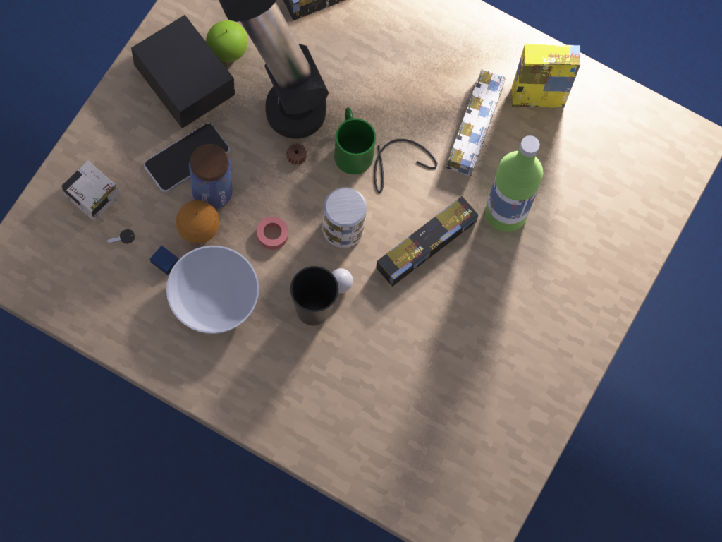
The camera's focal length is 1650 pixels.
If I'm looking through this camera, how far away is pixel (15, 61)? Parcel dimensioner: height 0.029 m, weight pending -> ~3.85 m
